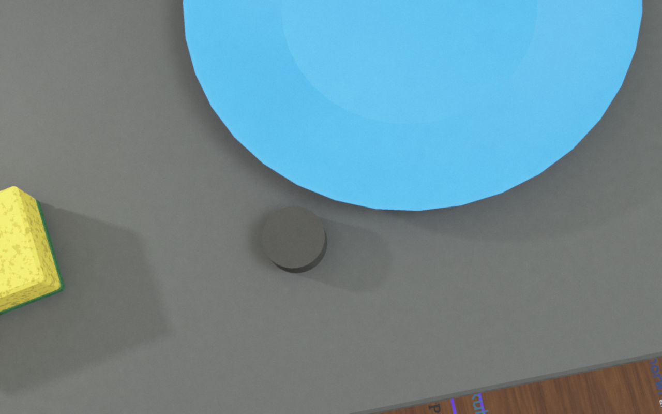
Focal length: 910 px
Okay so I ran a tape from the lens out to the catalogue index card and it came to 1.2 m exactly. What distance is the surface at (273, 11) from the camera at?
0.542 m
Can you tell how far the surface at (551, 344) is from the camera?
0.486 m
